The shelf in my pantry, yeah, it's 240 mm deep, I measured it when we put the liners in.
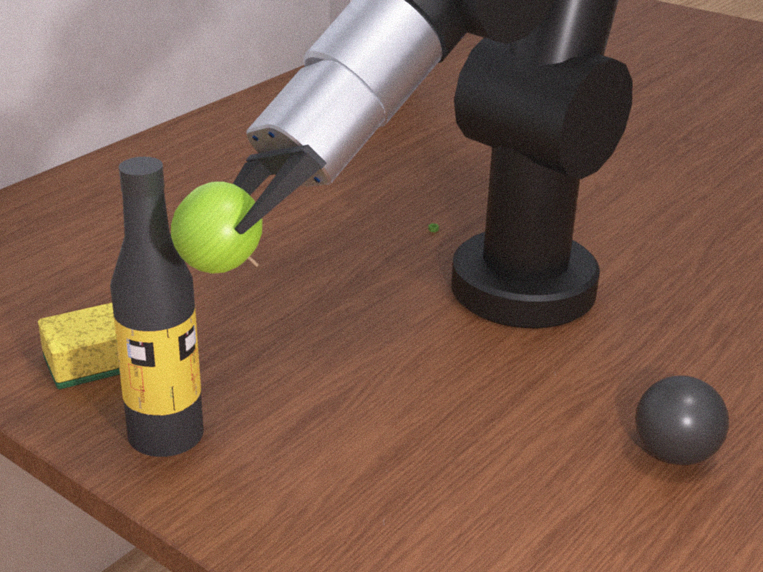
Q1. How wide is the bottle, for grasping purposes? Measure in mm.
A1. Maybe 58 mm.

